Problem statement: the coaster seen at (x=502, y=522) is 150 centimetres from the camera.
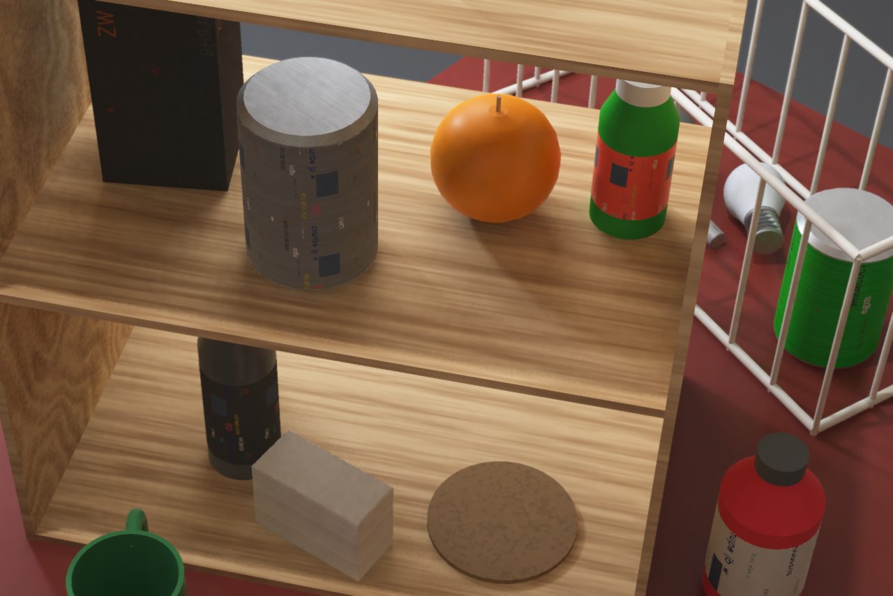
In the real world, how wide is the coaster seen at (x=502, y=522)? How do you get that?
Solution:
Distance from the camera: about 150.0 cm, as given
Opposite edges: (427, 522), (577, 522)
Span in pixels = 577 - 427 = 150 px
Focal length: about 1810 px
Physical span = distance from the camera * span in pixels / focal length = 150.0 * 150 / 1810 = 12.4 cm
